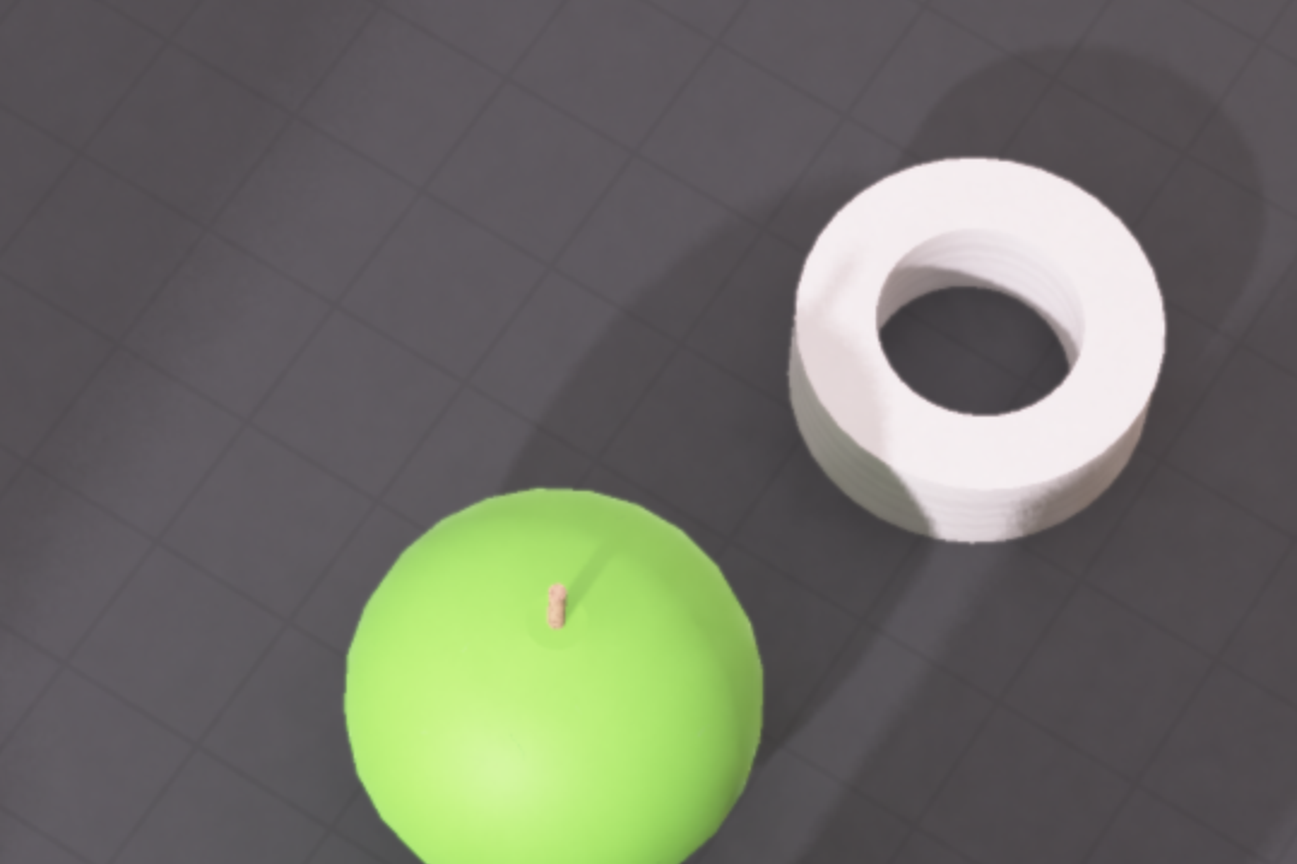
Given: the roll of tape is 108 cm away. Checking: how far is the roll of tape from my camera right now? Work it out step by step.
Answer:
Depth = 108.0 cm (given)
No estimate is needed, so the answer is 108.0 cm.
